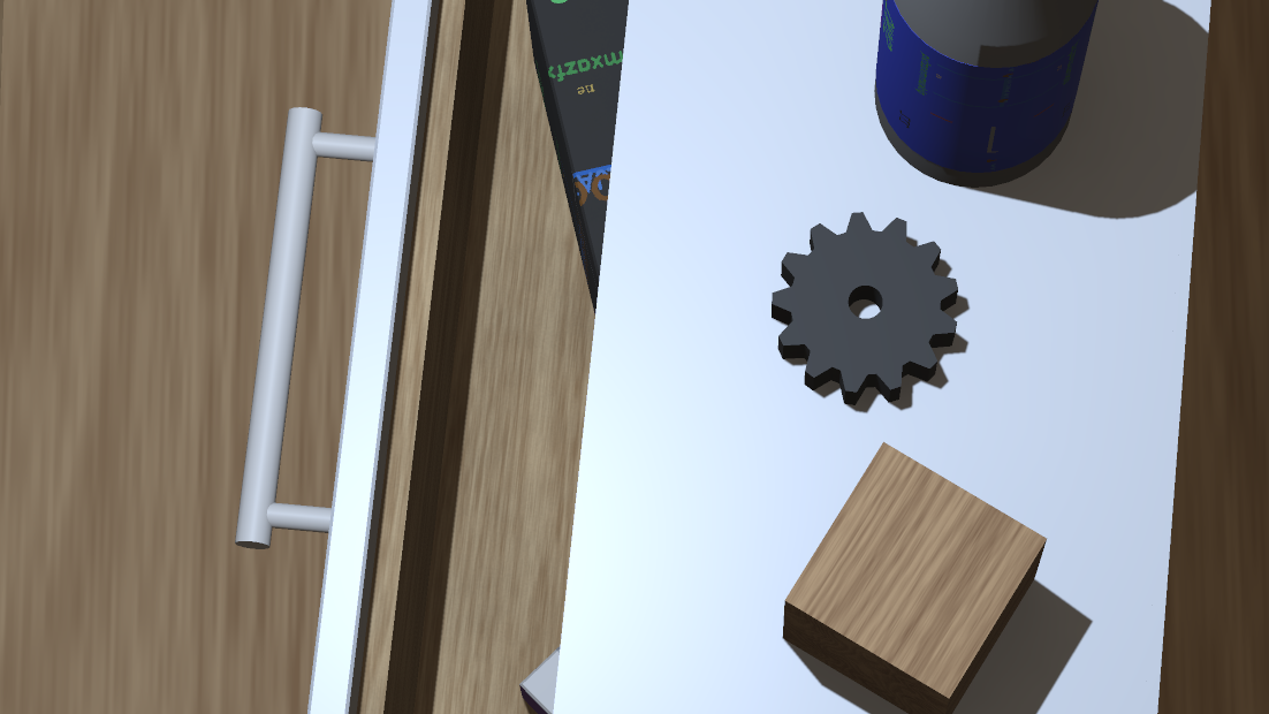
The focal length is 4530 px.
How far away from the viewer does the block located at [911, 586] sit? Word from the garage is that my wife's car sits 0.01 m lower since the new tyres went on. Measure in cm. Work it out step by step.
True size ≈ 5.6 cm
Endpoints: (826, 535), (998, 638)
Size in the image = √((998 - 826)² + (638 - 535)²) = 200 px
Distance from the camera = focal length × true size / size in the image = 4530 × 5.6 / 200 = 126.8 cm
